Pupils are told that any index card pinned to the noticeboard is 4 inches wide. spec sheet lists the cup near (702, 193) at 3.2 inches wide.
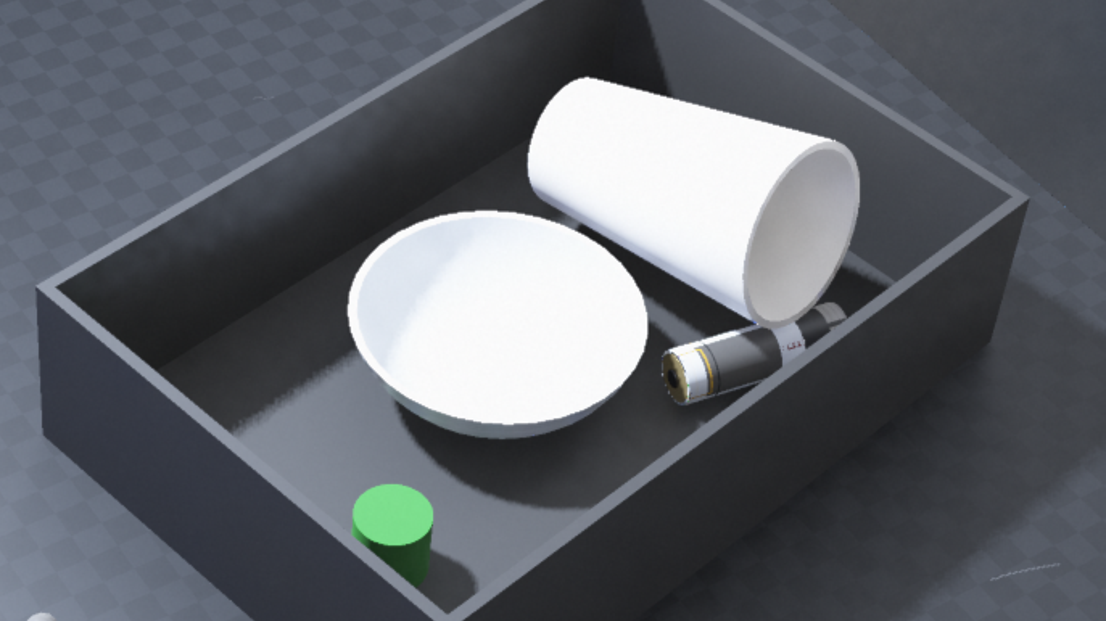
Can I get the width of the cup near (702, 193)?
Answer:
3.2 inches
